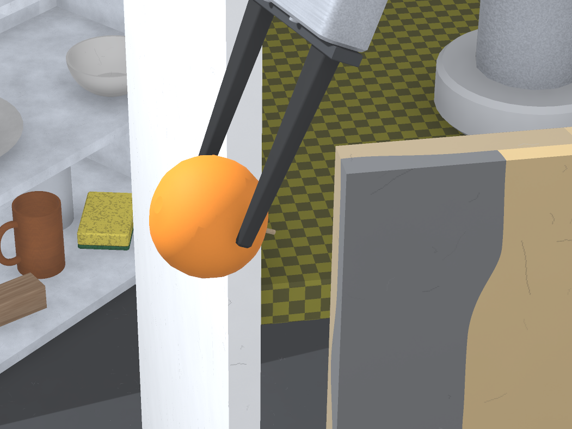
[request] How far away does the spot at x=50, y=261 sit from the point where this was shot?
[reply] 2318 millimetres.
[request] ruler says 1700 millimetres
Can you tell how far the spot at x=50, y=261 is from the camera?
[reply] 1700 millimetres.
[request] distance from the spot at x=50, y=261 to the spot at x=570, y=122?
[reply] 941 millimetres.
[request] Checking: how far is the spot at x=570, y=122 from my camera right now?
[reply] 843 millimetres.
